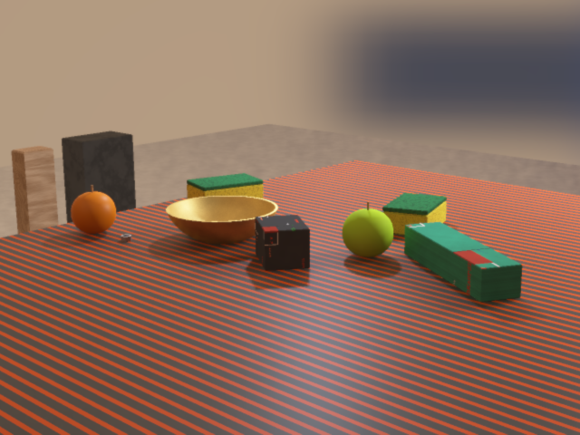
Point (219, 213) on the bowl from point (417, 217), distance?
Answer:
267 mm
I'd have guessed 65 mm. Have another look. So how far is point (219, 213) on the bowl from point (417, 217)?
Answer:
267 mm
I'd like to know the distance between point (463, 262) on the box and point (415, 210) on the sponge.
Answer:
223 mm
